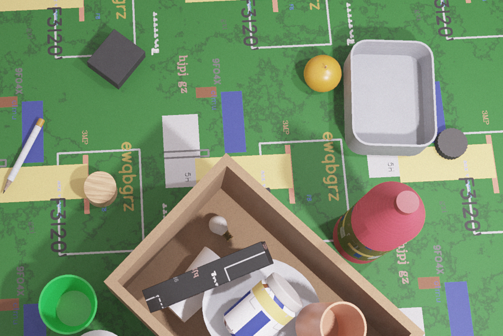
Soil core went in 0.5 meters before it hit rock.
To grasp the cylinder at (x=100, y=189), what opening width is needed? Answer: 0.05 meters
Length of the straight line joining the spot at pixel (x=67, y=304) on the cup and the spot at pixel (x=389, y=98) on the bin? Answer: 0.64 meters
